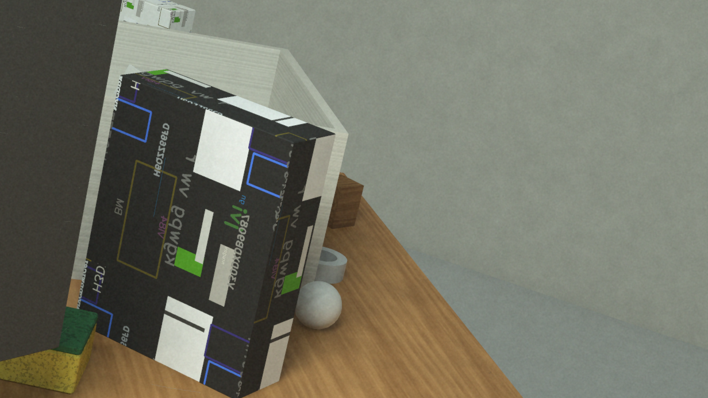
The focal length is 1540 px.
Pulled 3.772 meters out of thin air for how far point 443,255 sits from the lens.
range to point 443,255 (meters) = 4.38
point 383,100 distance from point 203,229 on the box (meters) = 3.176
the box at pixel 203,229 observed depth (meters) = 1.193
